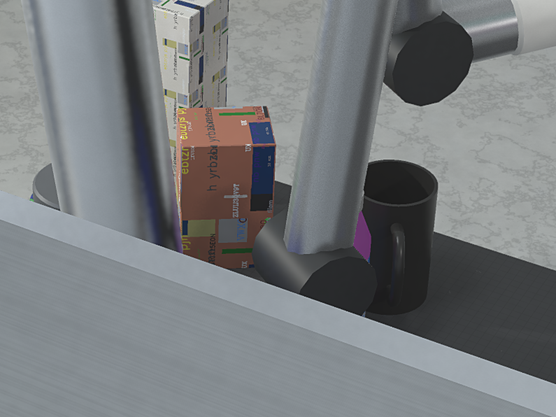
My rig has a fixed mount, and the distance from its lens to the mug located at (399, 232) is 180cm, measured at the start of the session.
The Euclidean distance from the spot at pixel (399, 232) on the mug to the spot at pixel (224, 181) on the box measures 21cm.
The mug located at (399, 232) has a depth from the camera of 180cm.
